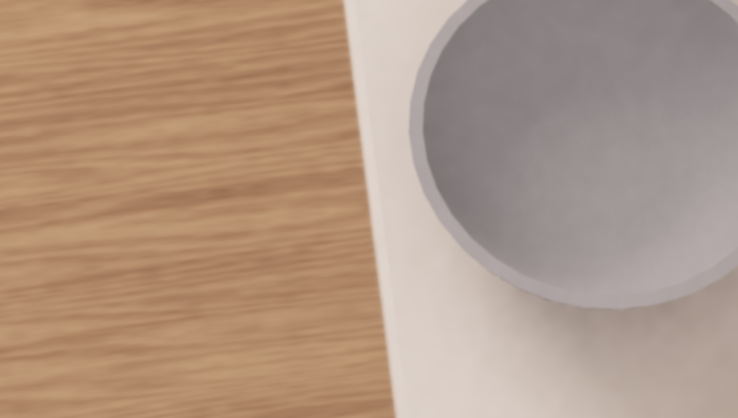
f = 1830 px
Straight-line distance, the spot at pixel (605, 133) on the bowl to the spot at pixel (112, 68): 73cm.
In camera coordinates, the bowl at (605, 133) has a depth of 41cm.
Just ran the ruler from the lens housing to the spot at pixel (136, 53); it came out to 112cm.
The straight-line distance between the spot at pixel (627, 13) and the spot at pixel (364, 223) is 67cm.
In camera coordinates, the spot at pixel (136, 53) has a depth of 112cm.
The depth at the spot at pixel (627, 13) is 41cm.
